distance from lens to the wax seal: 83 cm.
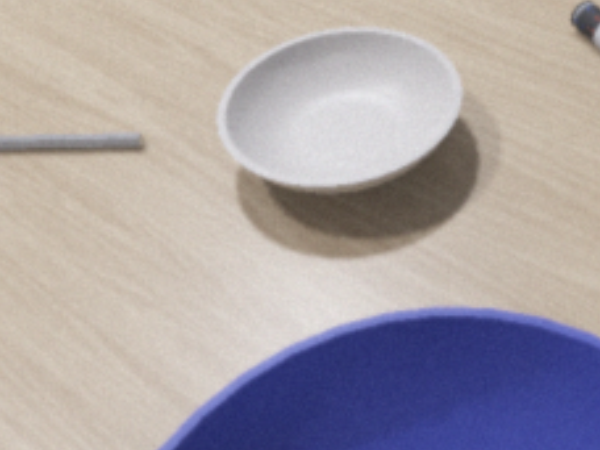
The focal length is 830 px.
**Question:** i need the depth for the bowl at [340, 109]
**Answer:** 35.6 cm

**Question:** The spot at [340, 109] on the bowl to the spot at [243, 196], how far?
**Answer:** 5.8 cm

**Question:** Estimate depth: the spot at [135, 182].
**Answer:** 35.4 cm

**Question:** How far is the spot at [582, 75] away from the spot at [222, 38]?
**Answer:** 17.8 cm

